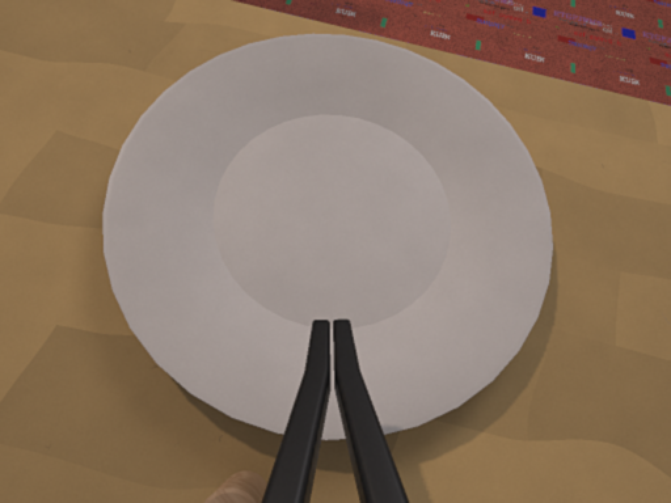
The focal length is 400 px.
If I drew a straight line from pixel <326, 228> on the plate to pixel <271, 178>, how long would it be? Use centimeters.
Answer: I'd say 4.5 centimeters.
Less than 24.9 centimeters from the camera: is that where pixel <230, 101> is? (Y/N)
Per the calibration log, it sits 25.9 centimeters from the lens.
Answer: N
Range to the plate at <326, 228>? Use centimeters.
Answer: Depth: 24.2 centimeters.
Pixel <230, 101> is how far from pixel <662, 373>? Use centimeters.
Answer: Straight line: 30.7 centimeters.
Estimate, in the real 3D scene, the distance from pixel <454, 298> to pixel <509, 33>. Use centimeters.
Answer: I get 170.8 centimeters.
